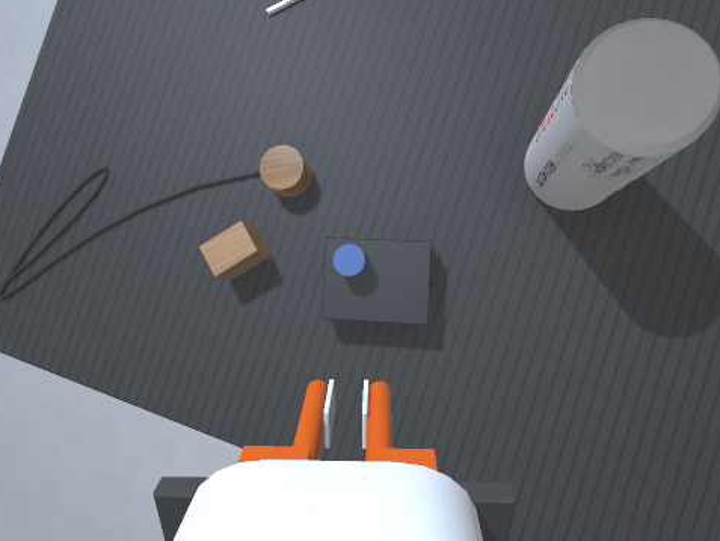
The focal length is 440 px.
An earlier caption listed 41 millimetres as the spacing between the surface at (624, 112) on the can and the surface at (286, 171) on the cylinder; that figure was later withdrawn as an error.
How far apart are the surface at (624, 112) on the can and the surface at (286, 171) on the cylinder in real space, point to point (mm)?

About 220 millimetres apart.

